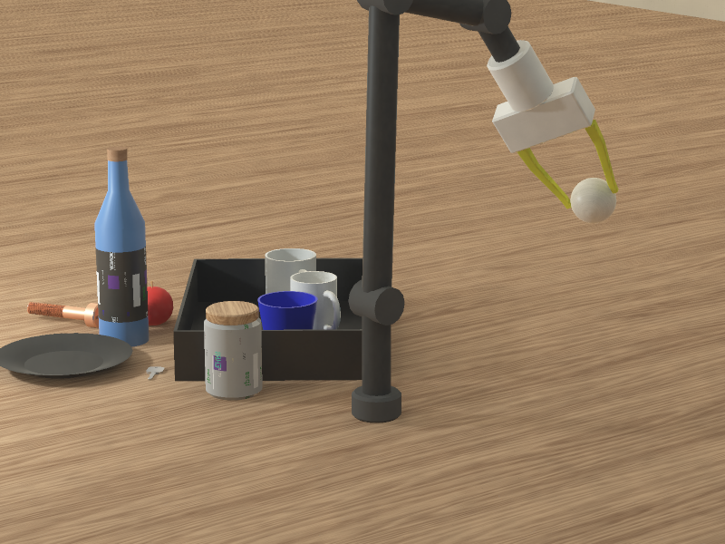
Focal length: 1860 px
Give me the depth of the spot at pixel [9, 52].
The camera is 5.68 m from the spot at pixel [9, 52].
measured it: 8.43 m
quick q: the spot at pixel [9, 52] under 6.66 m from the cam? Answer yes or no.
No
